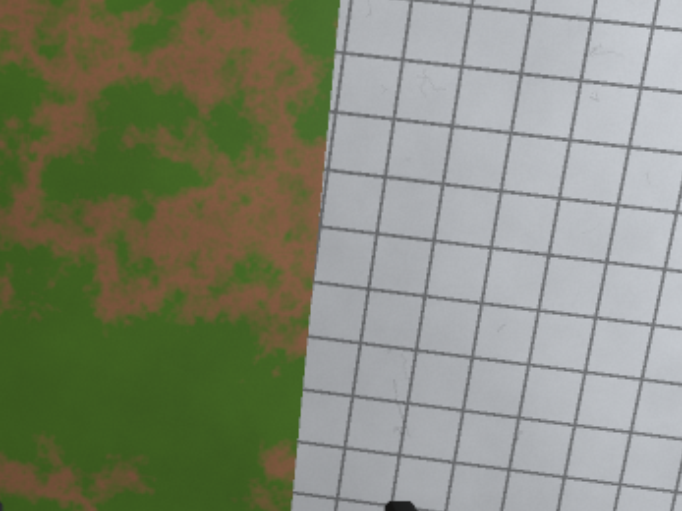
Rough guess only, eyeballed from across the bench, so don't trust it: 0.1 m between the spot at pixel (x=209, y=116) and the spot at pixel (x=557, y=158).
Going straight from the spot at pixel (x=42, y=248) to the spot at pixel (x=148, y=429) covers 0.07 m.
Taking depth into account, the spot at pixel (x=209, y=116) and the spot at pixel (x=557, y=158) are 0.11 m apart.
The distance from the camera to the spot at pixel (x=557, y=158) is 0.27 m.
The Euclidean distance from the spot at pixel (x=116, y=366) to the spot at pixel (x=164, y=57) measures 0.11 m.
